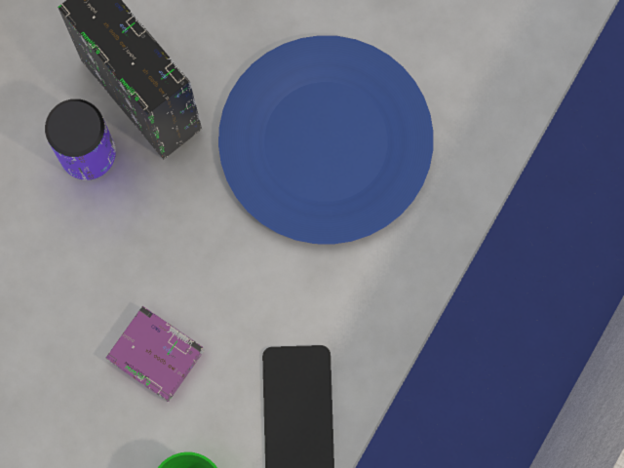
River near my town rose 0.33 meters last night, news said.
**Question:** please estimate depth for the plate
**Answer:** 2.2 meters

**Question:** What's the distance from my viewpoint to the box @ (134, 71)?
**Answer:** 2 meters

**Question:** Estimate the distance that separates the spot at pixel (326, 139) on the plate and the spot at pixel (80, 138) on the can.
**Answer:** 0.3 meters

